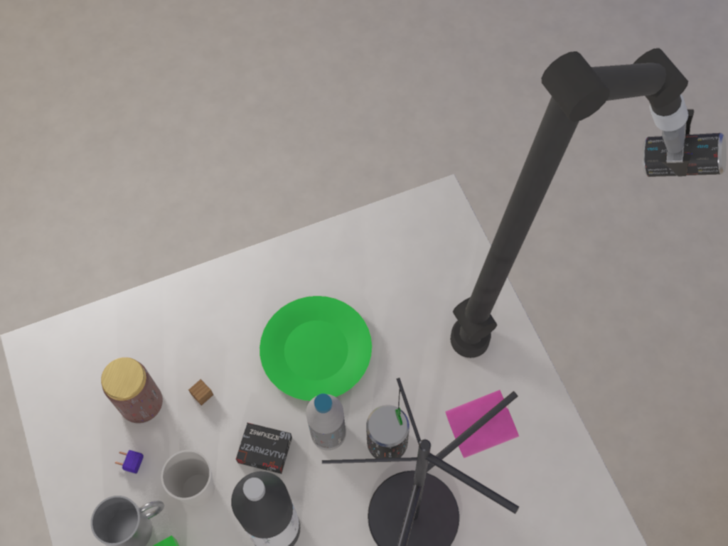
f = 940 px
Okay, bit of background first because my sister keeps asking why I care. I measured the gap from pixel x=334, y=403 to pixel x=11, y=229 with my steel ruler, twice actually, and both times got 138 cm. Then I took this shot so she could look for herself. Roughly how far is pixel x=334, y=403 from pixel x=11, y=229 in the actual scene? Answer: 138 cm
